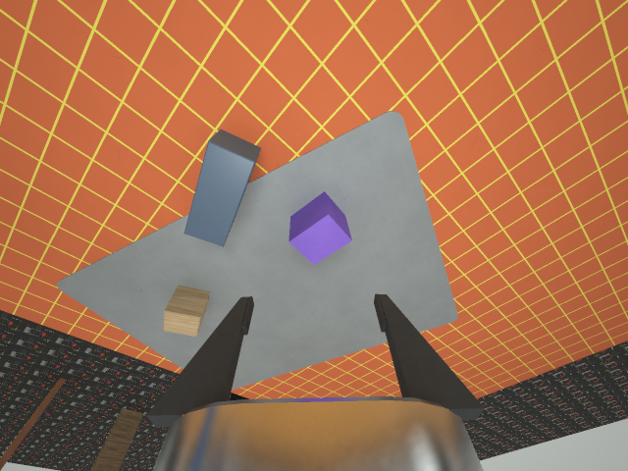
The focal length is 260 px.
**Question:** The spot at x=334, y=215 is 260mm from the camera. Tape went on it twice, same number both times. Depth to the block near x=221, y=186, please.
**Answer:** 233mm.

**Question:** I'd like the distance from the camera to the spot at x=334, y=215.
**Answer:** 260mm.

